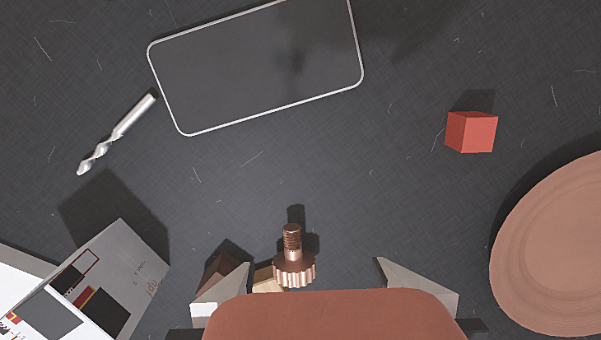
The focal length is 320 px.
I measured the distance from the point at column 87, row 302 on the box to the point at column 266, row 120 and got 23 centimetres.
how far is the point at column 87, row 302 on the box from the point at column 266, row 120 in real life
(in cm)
23
